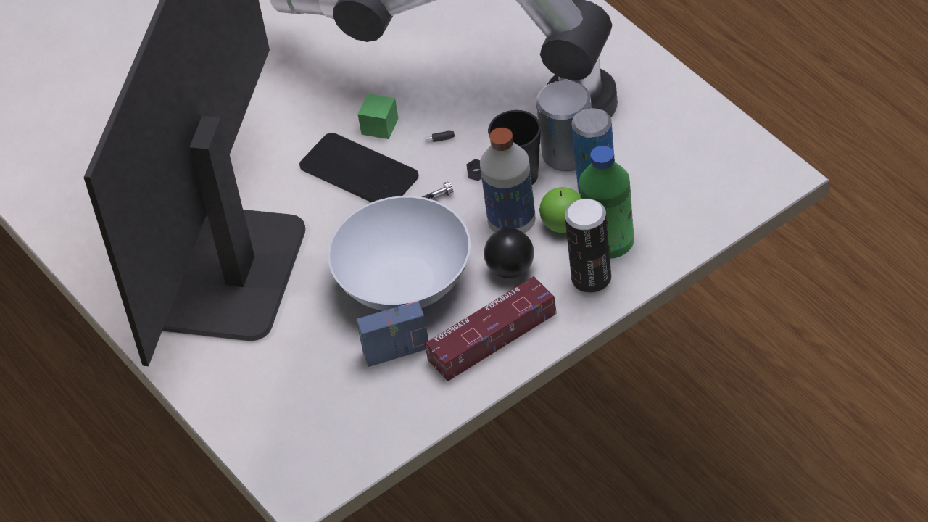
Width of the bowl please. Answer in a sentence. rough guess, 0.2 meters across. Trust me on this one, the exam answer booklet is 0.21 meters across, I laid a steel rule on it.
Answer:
My estimate is 0.19 meters.
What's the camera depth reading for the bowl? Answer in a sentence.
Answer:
I'd say 3.42 meters.
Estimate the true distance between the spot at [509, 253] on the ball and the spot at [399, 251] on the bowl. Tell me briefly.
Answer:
Roughly 0.17 meters in a straight line.
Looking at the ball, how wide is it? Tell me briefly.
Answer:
Close to 0.07 meters.
